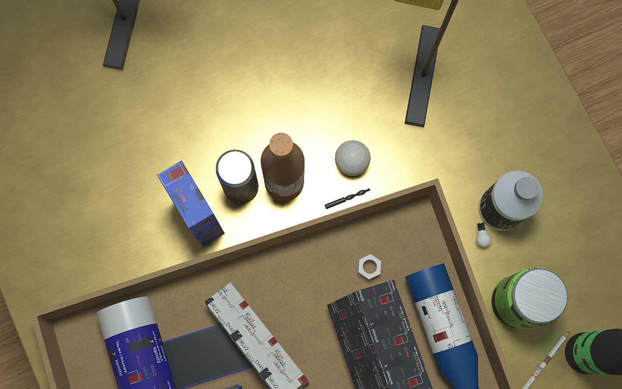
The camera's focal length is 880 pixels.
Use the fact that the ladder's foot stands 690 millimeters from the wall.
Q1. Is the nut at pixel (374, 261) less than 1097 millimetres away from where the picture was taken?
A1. nope

